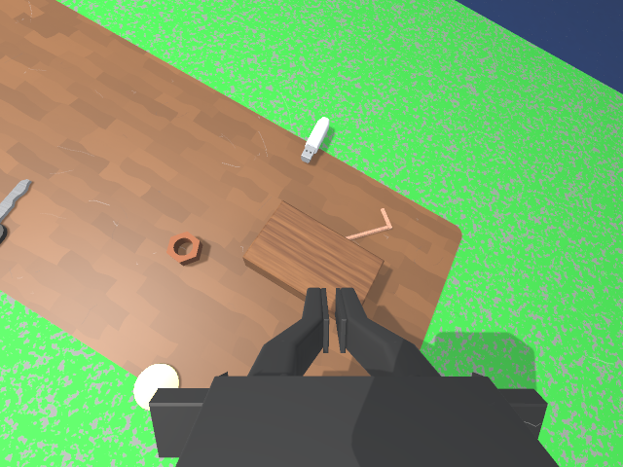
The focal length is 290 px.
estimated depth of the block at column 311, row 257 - 19 cm.
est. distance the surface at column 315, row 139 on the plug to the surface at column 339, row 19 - 17 cm.
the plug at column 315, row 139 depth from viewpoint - 23 cm.
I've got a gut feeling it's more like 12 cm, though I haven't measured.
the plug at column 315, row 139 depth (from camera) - 23 cm.
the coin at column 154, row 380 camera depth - 17 cm.
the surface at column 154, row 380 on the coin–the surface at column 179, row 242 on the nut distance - 9 cm.
